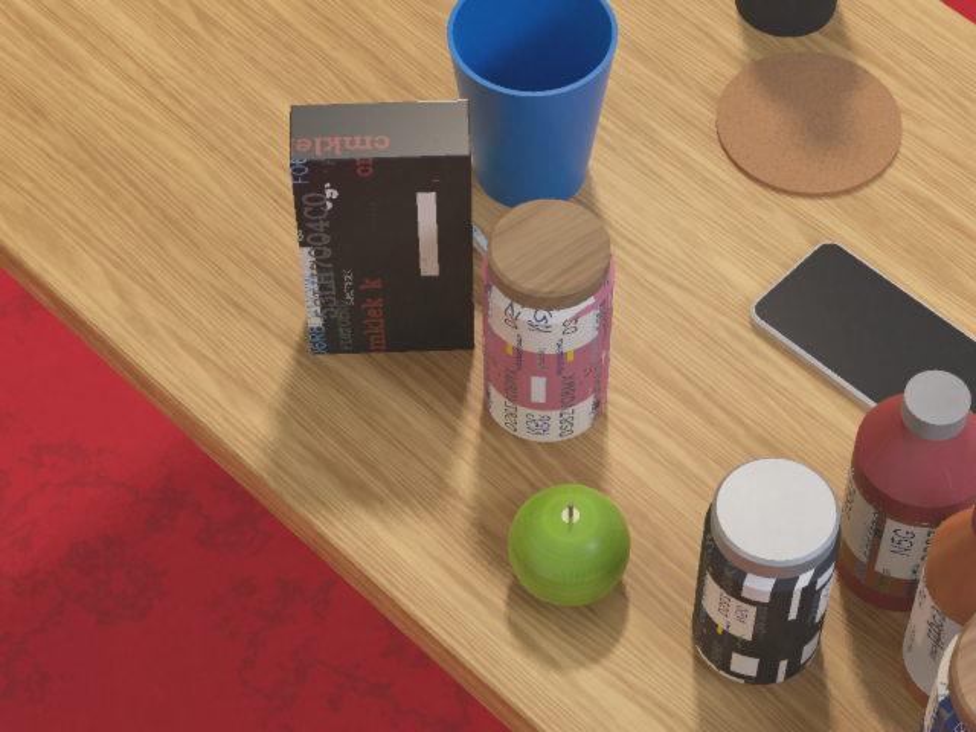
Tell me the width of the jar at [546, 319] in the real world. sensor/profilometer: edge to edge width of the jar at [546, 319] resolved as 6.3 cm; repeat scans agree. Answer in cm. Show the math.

Actual span: about 6.3 cm (your figure)
There's nothing to calculate: the width is 6.3 cm.
